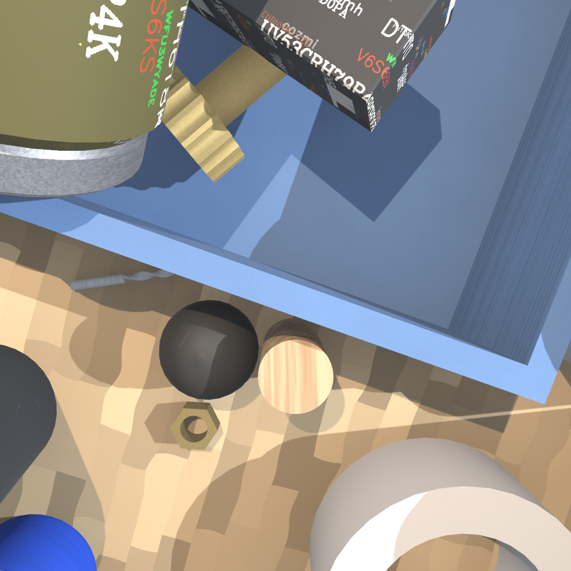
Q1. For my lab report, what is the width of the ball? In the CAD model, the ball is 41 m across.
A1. Roughly 41 mm. The 41 m figure must have the wrong number or unit.

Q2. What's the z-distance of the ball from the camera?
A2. Approx. 184 mm.

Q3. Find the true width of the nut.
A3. Approx. 19 mm.

